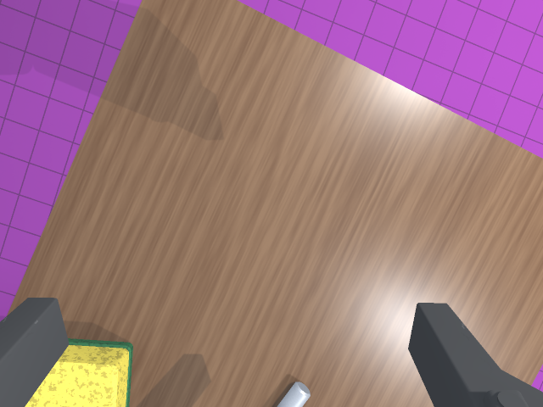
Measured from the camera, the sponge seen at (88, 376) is 7 inches away.
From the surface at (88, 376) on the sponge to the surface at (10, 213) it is 4 inches.
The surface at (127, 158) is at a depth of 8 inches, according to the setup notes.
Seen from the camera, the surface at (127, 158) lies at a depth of 8 inches.
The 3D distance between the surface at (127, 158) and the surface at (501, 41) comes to 9 inches.
